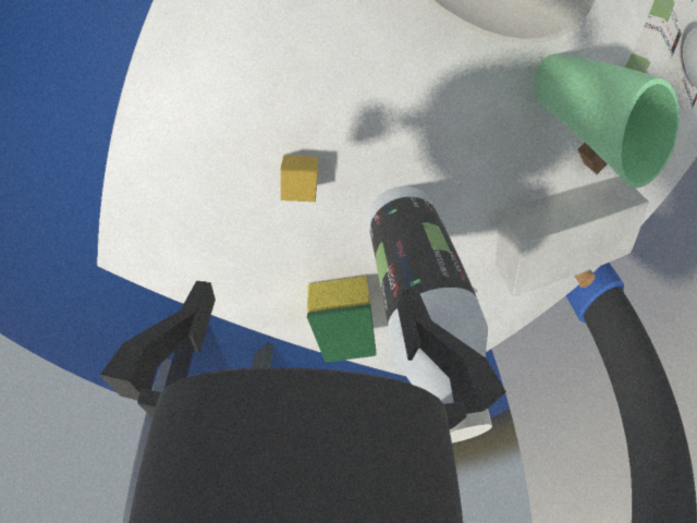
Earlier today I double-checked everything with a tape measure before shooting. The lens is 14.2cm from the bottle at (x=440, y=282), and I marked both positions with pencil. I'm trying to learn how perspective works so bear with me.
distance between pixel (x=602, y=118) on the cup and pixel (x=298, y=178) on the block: 17.1cm
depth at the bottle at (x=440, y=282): 14.2cm
